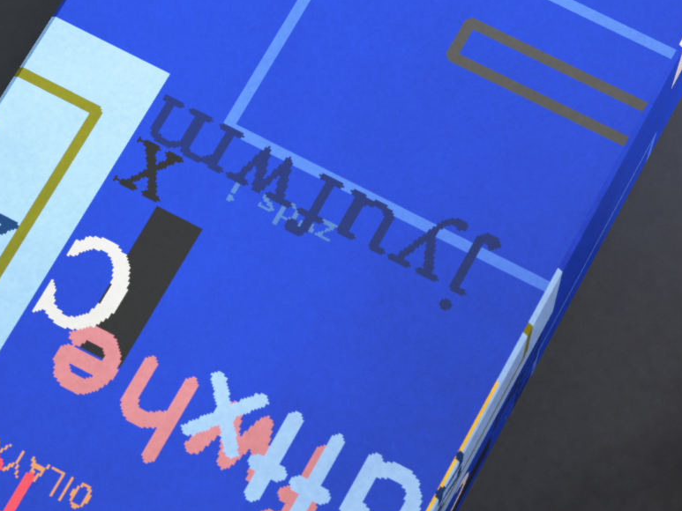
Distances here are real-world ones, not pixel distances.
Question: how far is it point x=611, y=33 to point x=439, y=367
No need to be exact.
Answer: ~6 cm

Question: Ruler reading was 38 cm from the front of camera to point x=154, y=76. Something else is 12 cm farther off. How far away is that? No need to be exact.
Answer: 50 cm

